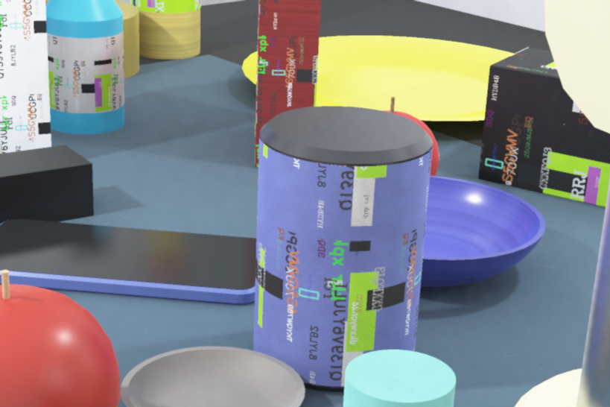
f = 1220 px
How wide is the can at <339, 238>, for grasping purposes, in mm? 72 mm
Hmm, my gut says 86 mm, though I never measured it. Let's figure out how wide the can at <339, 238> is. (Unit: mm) 72 mm
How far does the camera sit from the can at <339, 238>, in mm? 501 mm
